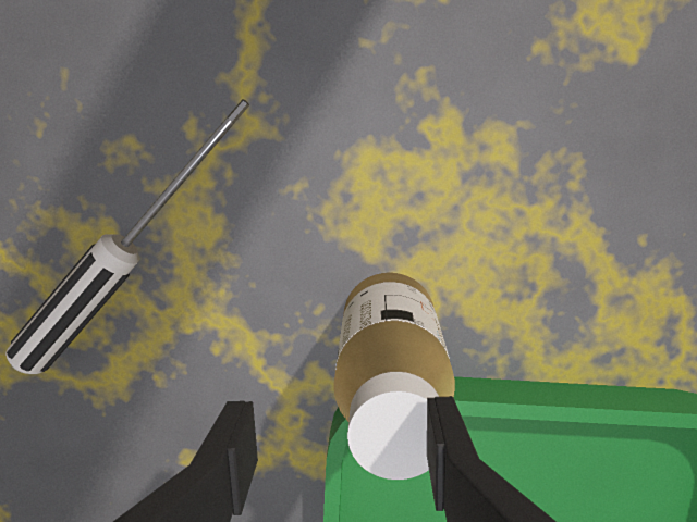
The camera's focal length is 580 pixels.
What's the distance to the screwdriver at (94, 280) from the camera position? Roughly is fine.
25 cm
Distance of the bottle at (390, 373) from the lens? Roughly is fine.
18 cm
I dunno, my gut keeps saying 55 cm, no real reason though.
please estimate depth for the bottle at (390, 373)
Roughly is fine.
18 cm
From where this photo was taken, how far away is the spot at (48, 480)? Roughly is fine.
30 cm
